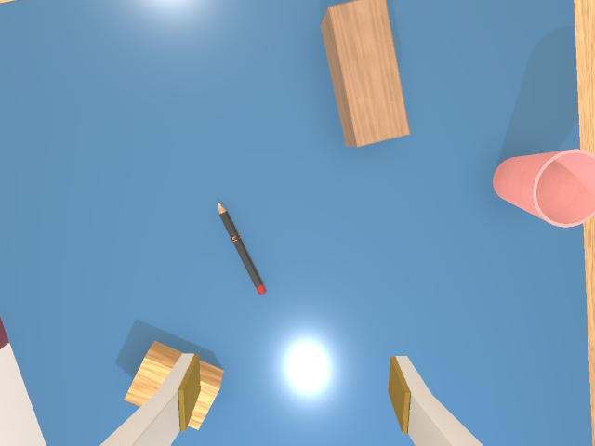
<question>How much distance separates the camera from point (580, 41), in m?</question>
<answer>1.312 m</answer>
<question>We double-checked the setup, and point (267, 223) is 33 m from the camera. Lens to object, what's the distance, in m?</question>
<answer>33 m can't be right. It looks like about 0.448 m.</answer>
